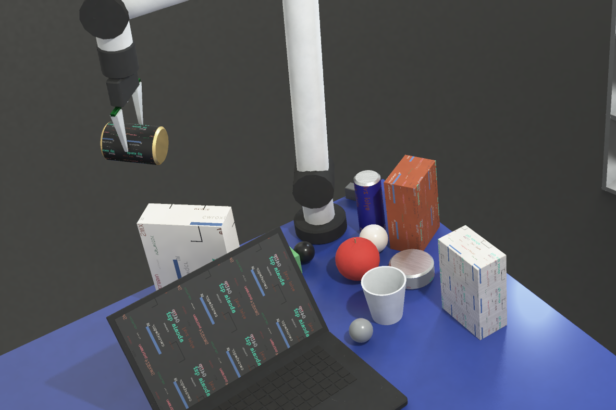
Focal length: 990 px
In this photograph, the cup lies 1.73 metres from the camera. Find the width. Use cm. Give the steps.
Distance ~ 173.0 cm (your figure)
Opposite edges: (365, 295), (404, 295)
Apparent size = 404 - 365 = 39 px
Real size = distance * apparent size / focal length = 173.0 * 39 / 990 = 6.8 cm
